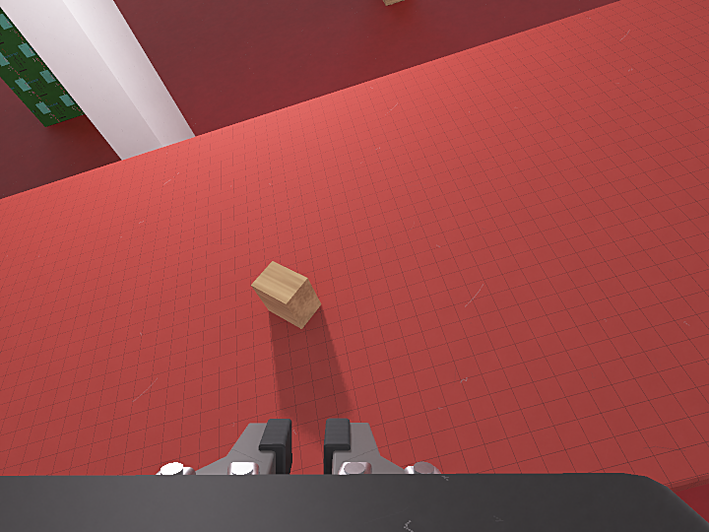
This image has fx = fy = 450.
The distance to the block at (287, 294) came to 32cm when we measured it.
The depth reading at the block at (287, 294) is 32cm.
